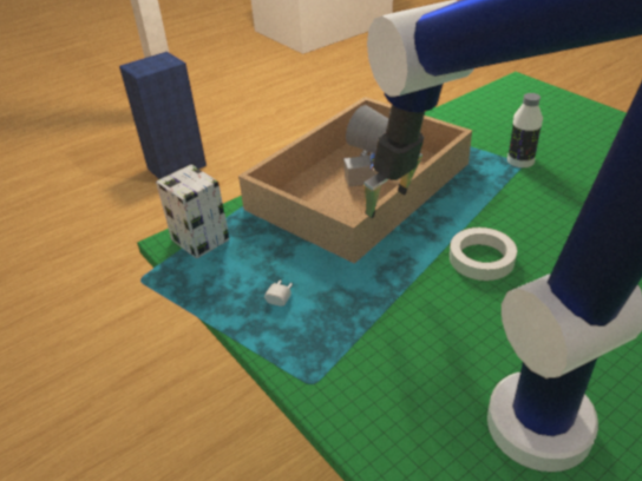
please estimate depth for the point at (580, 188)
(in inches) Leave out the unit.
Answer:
45.3
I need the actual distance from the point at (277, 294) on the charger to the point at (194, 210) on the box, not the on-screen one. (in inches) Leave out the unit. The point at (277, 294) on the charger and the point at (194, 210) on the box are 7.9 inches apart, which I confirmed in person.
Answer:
7.9
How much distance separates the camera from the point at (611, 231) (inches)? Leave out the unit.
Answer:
19.8
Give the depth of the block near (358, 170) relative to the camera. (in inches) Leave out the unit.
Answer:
46.2
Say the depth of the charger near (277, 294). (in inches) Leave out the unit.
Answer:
37.2
